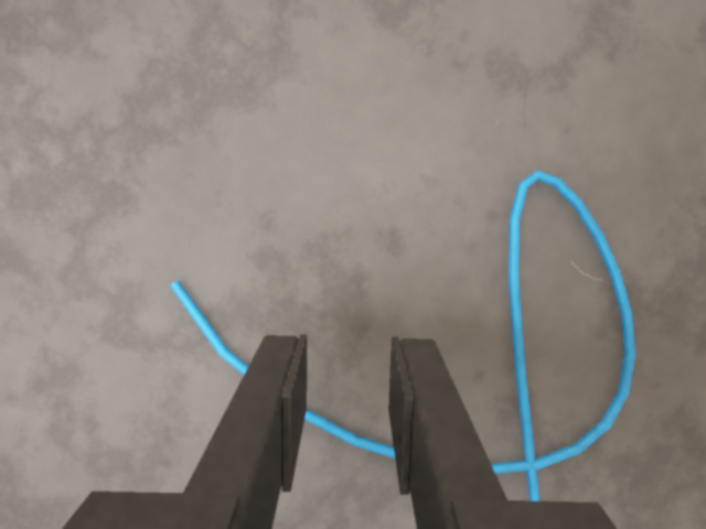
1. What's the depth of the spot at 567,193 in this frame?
Estimated at 18.6cm.
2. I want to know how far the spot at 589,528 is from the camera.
Roughly 6.5cm.
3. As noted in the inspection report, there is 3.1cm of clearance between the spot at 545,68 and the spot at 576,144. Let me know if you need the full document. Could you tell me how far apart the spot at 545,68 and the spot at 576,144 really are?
Straight line: 3.1cm.
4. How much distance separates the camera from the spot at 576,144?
That's 19.4cm.
